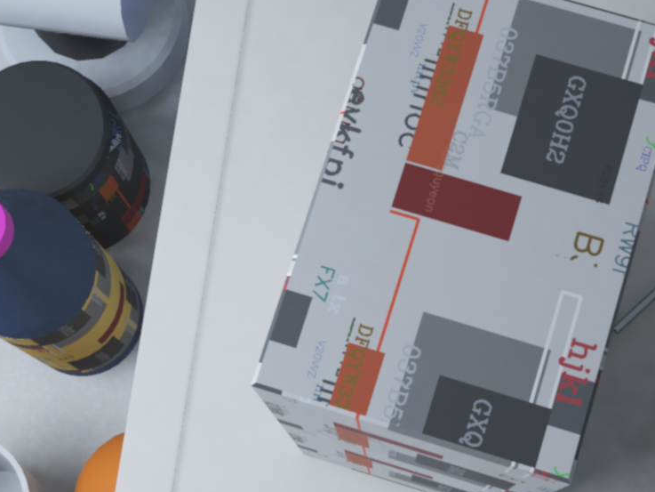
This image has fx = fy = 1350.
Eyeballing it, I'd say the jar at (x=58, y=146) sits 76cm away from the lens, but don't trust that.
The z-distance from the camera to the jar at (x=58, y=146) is 69.9cm.
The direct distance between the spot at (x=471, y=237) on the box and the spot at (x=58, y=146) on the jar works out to 46.9cm.
